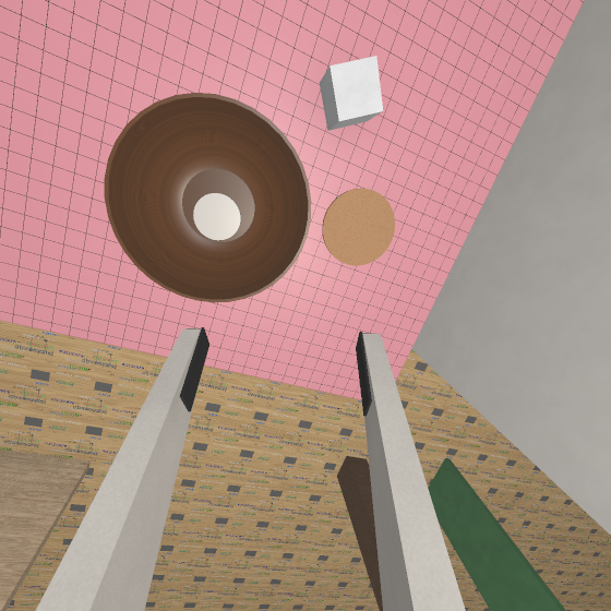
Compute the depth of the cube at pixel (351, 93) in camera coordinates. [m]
I'd estimate 0.278 metres.
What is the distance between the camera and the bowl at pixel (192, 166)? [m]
Roughly 0.309 metres from the viewpoint.
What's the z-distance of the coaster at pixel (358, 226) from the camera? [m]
Roughly 0.359 metres from the viewpoint.
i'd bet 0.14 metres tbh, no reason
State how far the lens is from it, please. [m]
Roughly 0.359 metres from the viewpoint.
